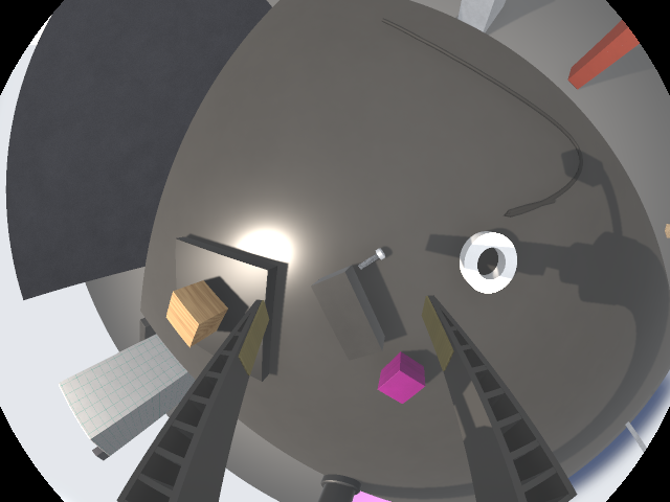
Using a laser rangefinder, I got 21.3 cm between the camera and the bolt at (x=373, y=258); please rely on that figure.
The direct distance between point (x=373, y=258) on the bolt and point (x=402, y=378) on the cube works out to 12.2 cm.
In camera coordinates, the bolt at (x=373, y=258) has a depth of 21.3 cm.
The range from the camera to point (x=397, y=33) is 17 cm.
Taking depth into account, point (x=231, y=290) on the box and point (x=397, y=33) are 35.9 cm apart.
